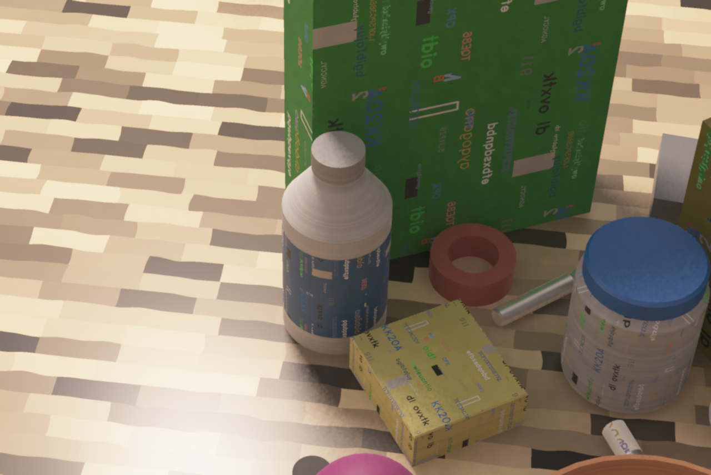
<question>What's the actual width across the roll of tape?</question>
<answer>about 53 millimetres</answer>
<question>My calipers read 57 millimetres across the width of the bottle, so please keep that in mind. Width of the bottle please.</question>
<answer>57 millimetres</answer>
